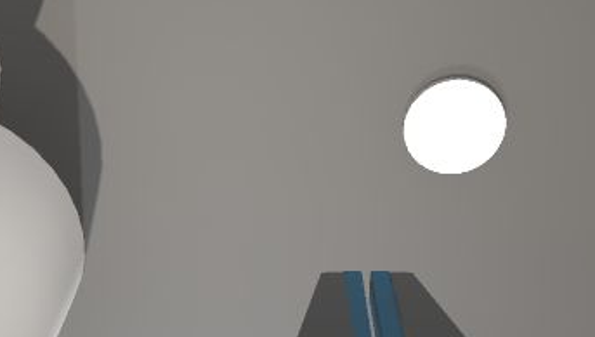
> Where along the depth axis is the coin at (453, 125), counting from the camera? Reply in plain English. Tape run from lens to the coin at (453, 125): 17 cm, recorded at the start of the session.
Based on your figure, 17 cm.
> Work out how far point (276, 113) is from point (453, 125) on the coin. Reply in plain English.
It comes to 3.7 cm.
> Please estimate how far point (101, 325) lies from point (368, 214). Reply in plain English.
Straight line: 7.1 cm.
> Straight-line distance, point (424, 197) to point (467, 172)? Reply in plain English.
I get 1.1 cm.
